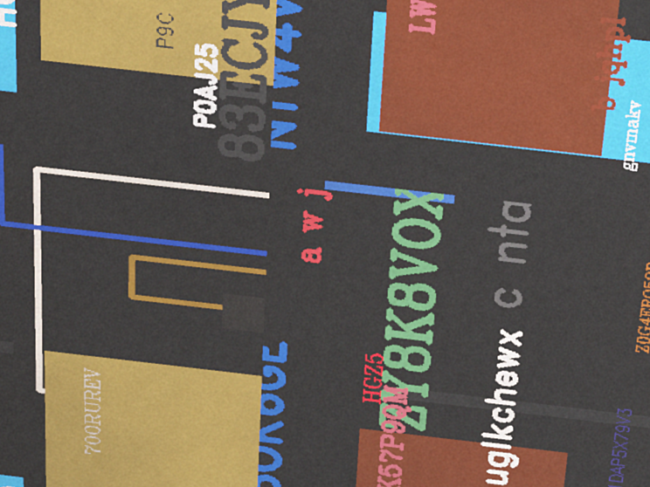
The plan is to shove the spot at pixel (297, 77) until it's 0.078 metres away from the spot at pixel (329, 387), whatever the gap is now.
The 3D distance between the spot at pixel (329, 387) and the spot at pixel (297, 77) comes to 0.079 metres.
